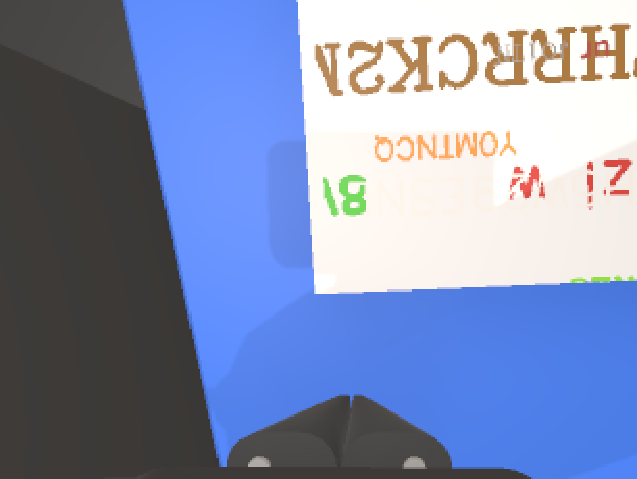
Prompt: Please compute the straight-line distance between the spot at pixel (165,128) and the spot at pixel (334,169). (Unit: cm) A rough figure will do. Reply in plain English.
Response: Estimated: 7 cm.

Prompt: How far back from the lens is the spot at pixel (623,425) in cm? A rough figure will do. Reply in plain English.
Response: Roughly 15 cm from the viewpoint.

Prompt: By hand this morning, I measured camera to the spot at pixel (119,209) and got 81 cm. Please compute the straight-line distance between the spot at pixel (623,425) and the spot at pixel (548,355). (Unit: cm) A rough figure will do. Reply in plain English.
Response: 4 cm

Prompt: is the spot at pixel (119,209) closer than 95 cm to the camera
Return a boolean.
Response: True

